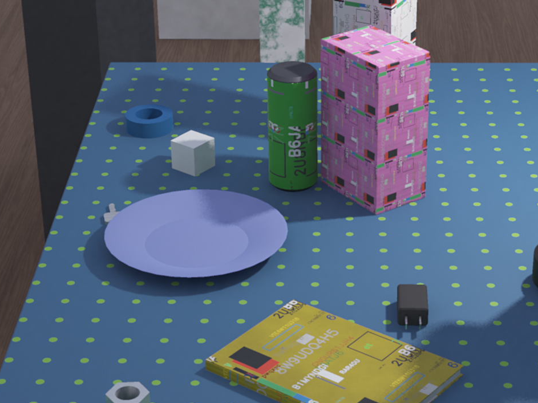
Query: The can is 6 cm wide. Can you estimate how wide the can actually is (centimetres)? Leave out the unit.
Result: 6
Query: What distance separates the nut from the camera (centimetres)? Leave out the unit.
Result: 148
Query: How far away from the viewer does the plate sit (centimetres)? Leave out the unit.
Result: 178
